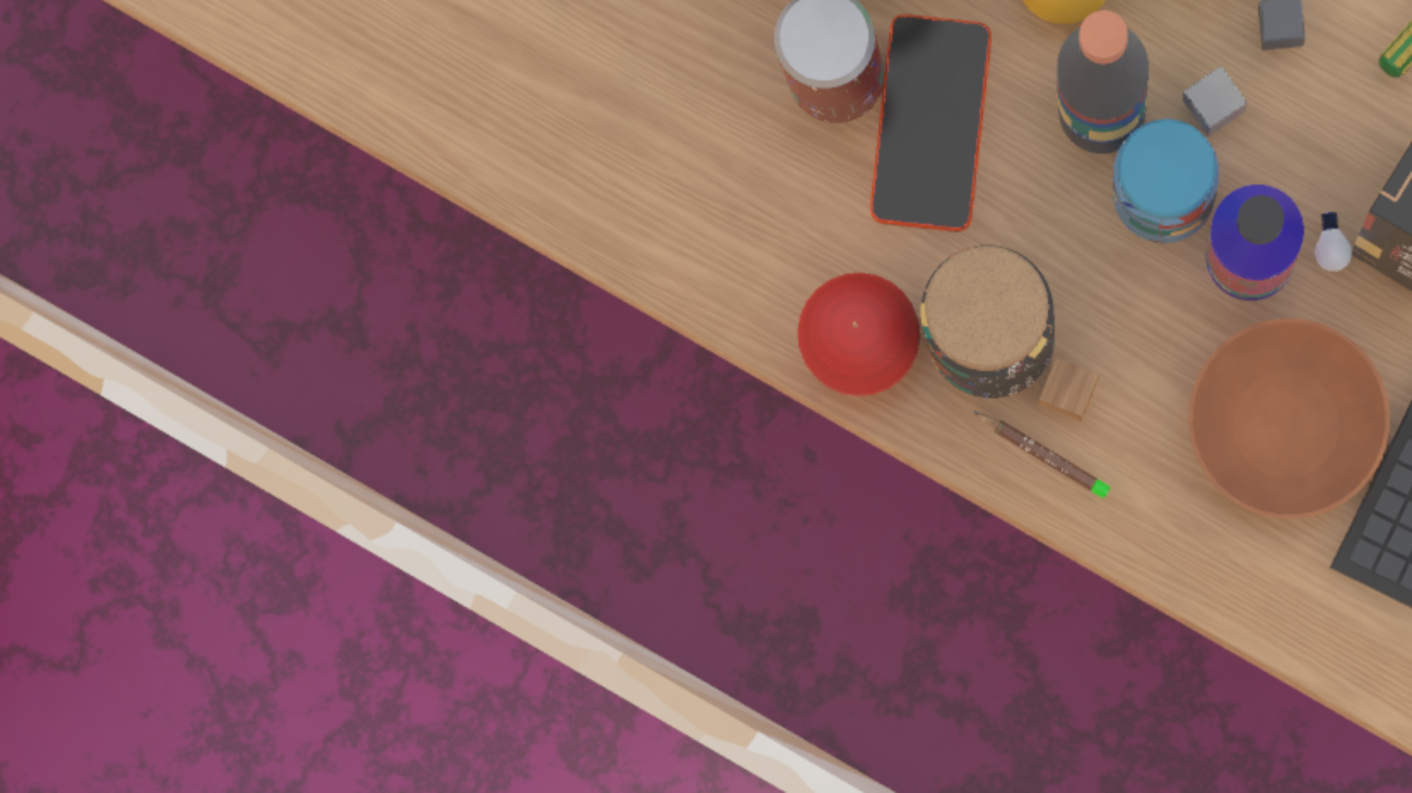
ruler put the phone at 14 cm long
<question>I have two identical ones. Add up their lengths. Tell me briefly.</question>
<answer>That comes to 28 cm.</answer>
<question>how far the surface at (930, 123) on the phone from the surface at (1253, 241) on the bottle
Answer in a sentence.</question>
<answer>A string stretched from the surface at (930, 123) on the phone to the surface at (1253, 241) on the bottle would measure 27 cm.</answer>
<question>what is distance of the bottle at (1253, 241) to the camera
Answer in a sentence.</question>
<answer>Measured from the camera, the bottle at (1253, 241) is 233 cm away.</answer>
